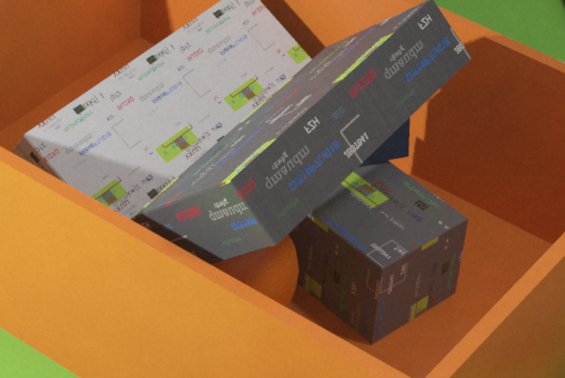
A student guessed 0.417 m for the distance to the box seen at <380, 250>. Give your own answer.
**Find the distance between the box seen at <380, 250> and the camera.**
Close to 0.887 m.

